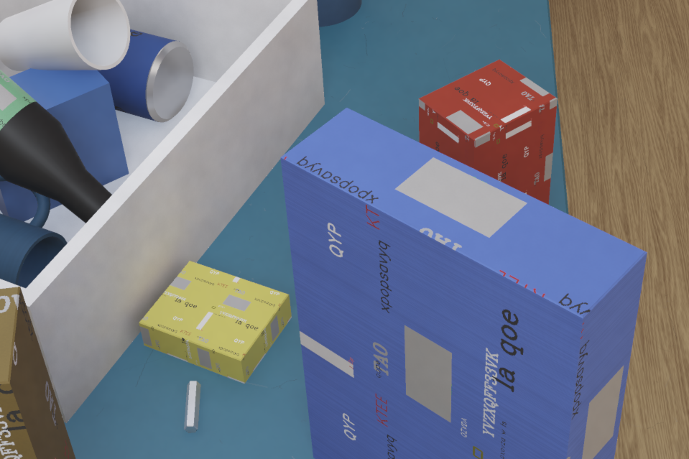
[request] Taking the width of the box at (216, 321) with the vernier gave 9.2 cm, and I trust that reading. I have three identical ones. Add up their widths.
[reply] It works out to 27.6 cm.
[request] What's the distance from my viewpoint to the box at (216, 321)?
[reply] 89.2 cm.
